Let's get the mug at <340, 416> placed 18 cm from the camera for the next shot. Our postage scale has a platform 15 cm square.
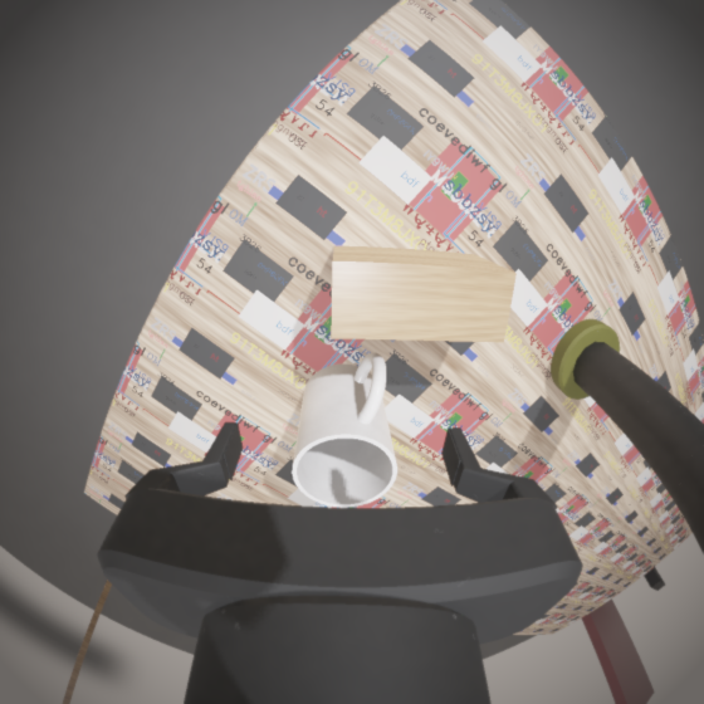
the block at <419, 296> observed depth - 20.7 cm.
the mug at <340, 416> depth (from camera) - 23.6 cm.
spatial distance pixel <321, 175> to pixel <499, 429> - 31.4 cm.
